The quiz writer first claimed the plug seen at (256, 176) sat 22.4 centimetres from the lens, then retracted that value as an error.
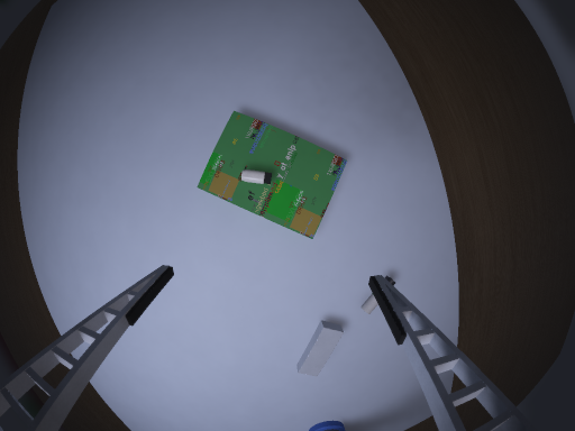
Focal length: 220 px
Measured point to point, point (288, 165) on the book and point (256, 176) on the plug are 5 centimetres apart.
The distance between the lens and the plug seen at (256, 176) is 29.6 centimetres.
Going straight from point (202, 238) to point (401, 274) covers 34.4 centimetres.
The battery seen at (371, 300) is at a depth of 33.8 centimetres.
